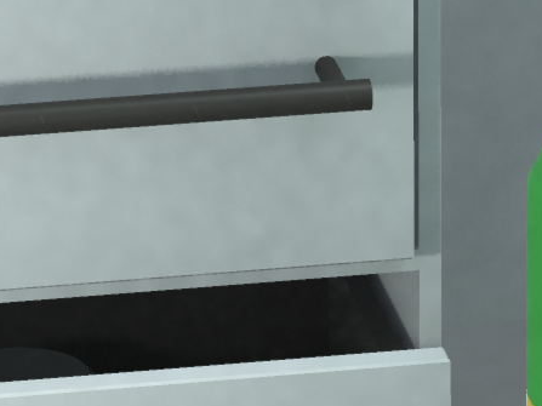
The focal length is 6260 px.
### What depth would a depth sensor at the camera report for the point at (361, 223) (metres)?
2.21

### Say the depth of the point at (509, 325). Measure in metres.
2.6

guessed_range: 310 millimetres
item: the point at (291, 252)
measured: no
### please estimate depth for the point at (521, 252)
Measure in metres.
2.96

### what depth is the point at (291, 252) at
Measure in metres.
2.21

